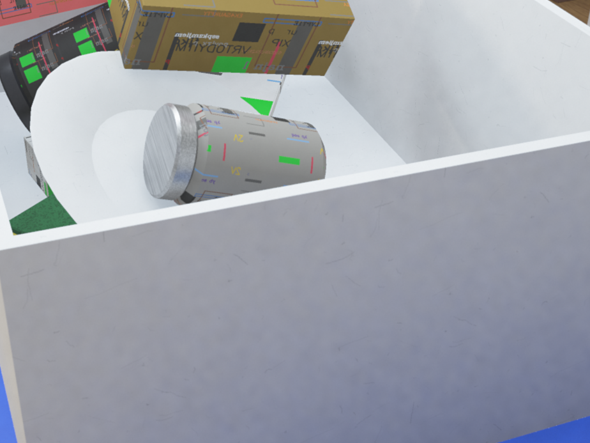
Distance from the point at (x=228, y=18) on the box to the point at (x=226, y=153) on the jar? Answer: 12.6 centimeters
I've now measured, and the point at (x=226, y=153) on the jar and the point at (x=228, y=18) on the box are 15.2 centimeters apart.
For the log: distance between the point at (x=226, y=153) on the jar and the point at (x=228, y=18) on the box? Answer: 15.2 centimeters
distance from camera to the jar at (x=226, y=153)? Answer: 79.8 centimeters
